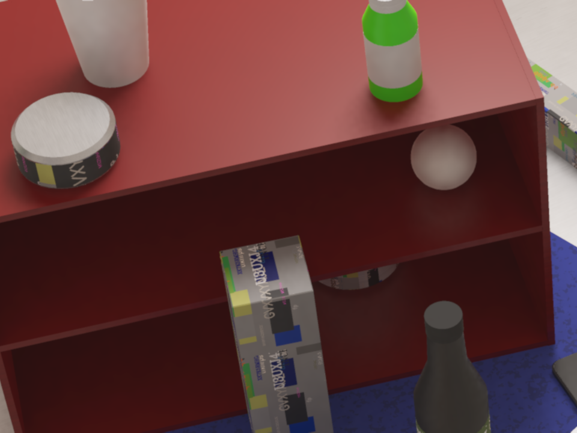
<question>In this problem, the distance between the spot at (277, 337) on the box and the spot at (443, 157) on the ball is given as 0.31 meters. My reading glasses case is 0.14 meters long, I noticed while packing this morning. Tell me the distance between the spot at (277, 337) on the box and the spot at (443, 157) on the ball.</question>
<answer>Based on your figure, 0.31 meters.</answer>
